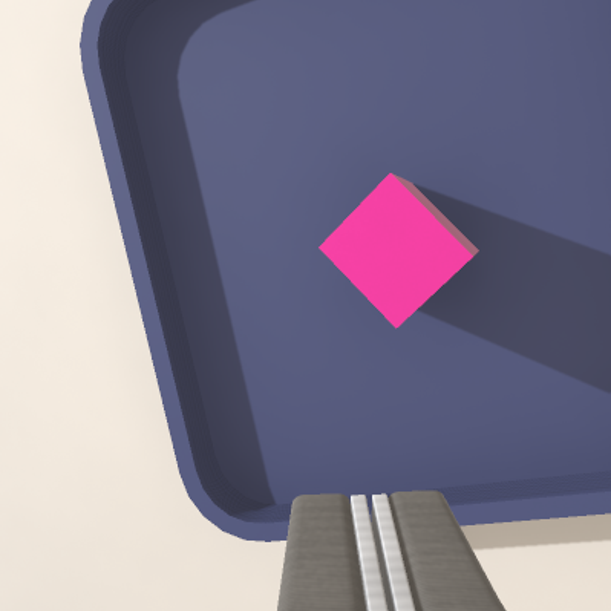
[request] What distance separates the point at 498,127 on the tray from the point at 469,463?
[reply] roughly 11.8 centimetres
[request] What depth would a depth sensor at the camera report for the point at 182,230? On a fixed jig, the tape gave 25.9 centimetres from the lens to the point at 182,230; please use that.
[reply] 25.9 centimetres
